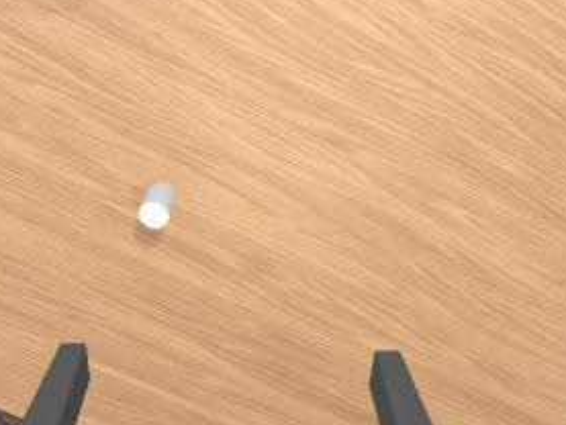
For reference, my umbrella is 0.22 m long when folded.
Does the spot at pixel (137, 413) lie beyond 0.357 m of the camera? yes
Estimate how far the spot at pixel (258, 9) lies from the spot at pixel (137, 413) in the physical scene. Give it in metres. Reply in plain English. The straight-line distance between the spot at pixel (137, 413) and the spot at pixel (258, 9) is 0.389 m.
